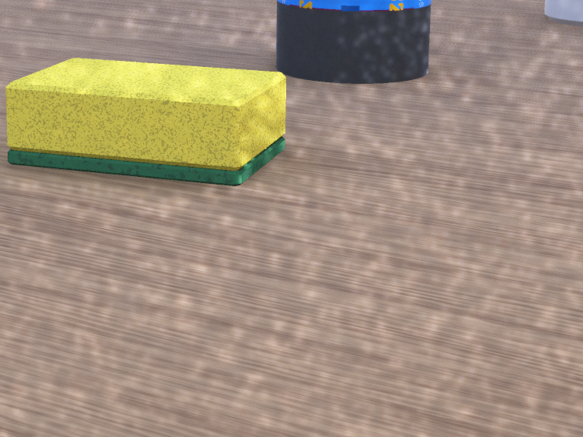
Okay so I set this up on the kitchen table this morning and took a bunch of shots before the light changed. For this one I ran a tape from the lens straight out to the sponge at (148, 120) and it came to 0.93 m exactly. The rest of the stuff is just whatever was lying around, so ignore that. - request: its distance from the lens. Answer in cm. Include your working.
Distance from the camera = 93.0 cm (given)
So the depth is 93.0 cm.
